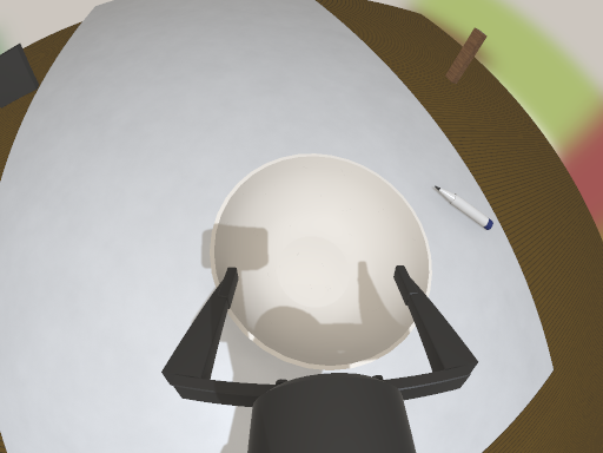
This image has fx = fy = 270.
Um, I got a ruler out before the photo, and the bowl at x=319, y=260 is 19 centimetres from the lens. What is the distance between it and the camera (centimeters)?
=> 19
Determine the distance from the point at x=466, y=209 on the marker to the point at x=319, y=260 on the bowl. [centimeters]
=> 16.4
